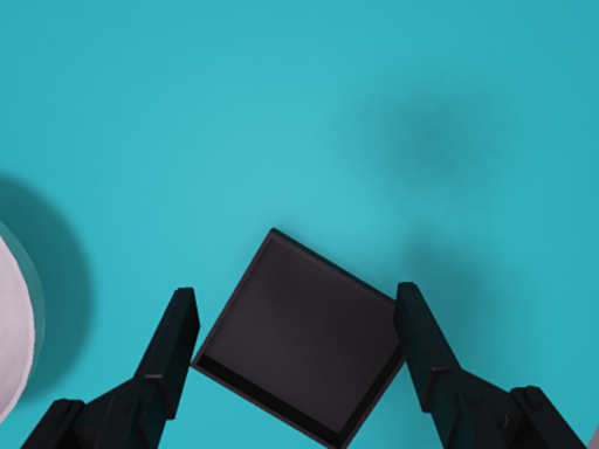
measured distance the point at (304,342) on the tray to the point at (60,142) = 0.21 m
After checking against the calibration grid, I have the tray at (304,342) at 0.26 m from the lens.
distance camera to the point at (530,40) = 0.23 m
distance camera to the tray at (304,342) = 0.26 m
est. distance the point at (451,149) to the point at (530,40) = 0.08 m
